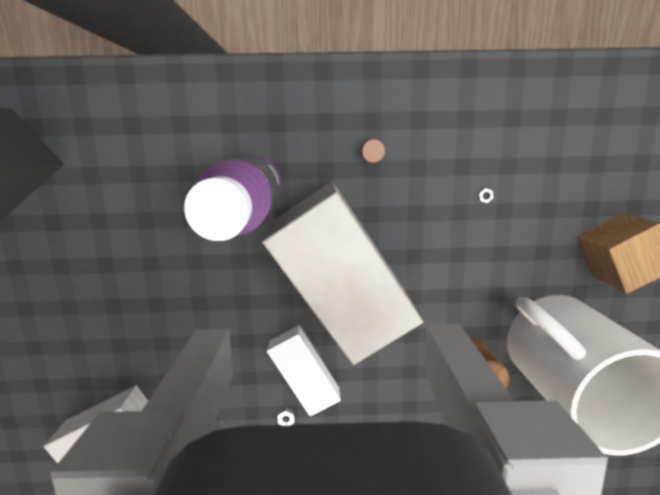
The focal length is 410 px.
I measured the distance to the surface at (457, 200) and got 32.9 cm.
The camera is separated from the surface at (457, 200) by 32.9 cm.
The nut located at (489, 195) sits 32.7 cm from the camera.
